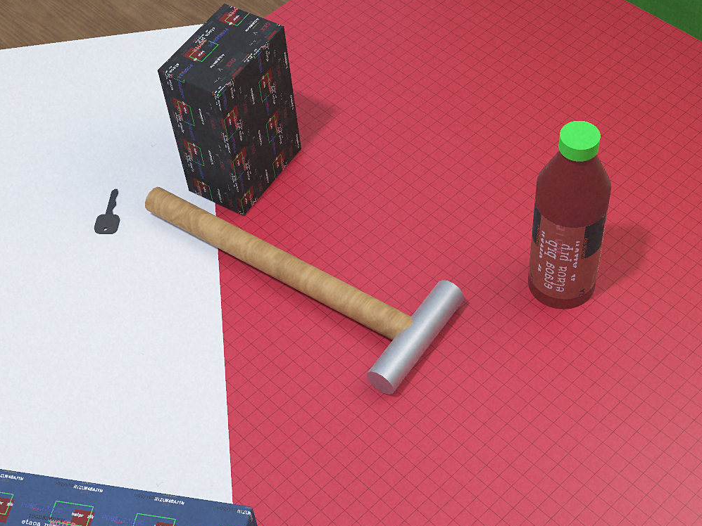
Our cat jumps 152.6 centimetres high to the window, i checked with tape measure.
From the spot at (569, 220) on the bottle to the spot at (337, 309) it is 21.8 centimetres.
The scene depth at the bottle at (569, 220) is 92.7 centimetres.
